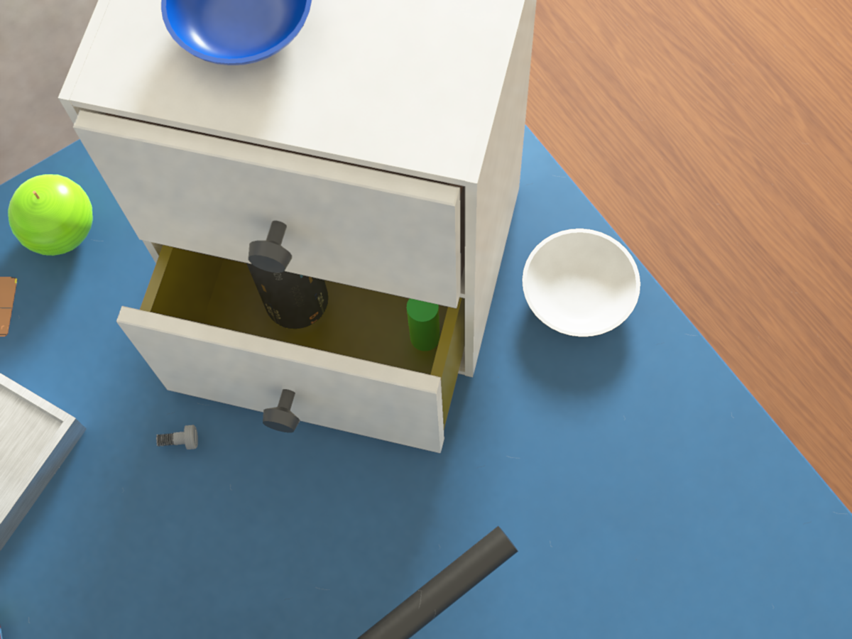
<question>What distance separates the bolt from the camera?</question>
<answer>The distance between the lens and the bolt is 93.9 cm.</answer>
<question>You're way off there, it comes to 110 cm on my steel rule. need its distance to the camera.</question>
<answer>Along the camera's viewing axis, the bolt is 110 cm out.</answer>
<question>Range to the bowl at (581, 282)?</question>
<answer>Seen from the camera, the bowl at (581, 282) lies at a depth of 115.8 cm.</answer>
